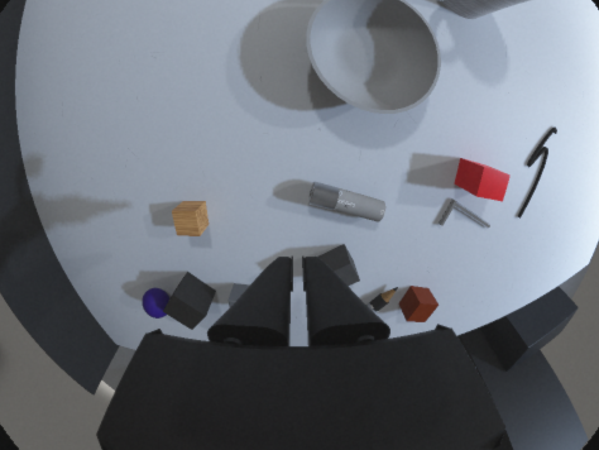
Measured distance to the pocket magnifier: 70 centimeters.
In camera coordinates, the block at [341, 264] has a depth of 21 centimeters.
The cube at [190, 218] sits 19 centimeters from the camera.
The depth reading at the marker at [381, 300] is 26 centimeters.
